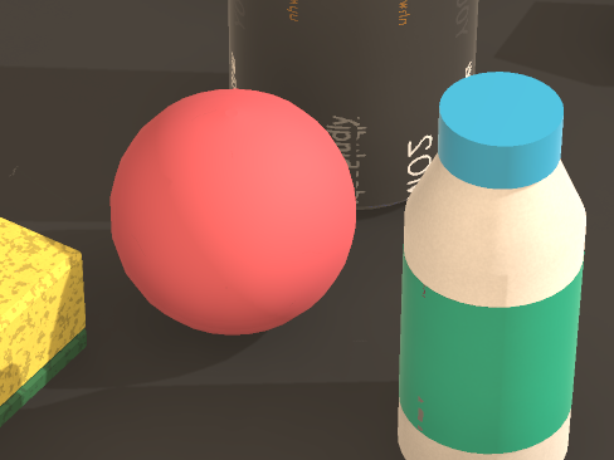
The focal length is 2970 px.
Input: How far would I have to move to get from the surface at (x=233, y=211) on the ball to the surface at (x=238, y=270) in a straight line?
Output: 0.6 inches.
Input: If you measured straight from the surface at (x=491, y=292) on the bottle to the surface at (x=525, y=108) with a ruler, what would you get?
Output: 1.8 inches.
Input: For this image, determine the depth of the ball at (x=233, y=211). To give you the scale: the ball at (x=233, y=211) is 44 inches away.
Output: 44 inches.
